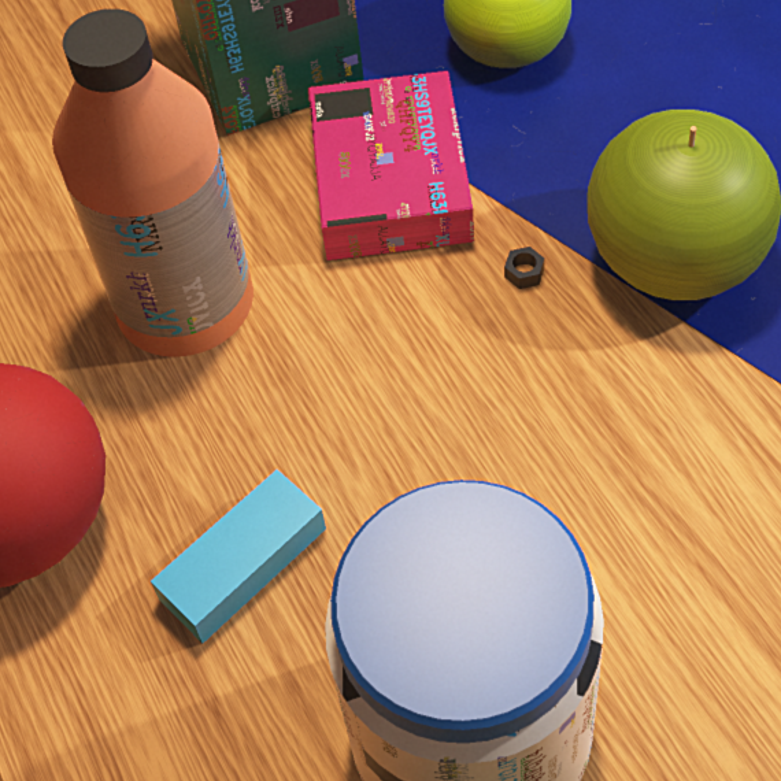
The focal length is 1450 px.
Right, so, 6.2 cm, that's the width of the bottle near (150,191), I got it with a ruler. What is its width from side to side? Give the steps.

Real size ≈ 6.2 cm (as stated)
So the width is 6.2 cm.
